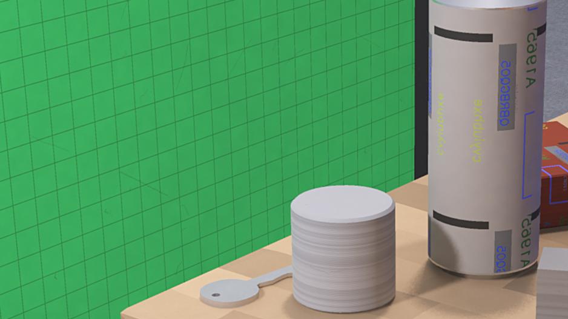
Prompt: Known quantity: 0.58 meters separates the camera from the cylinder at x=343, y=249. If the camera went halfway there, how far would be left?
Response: 0.29 meters

